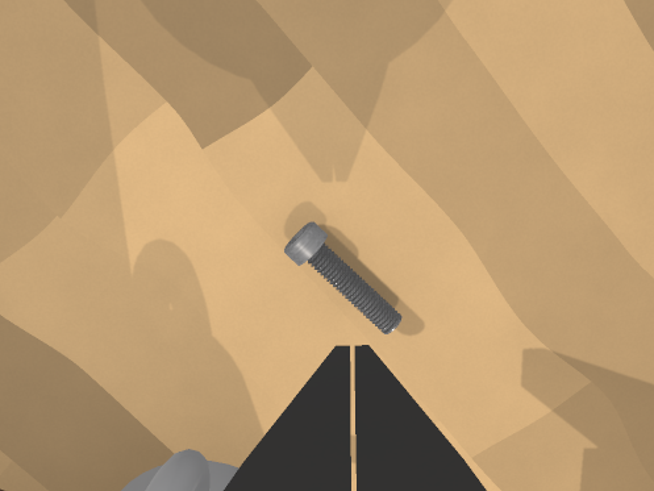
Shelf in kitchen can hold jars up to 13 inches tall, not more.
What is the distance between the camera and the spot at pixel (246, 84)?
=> 5.8 inches
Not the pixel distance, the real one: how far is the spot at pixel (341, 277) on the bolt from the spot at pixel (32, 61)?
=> 4.1 inches
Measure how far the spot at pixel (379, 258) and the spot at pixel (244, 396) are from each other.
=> 2.5 inches
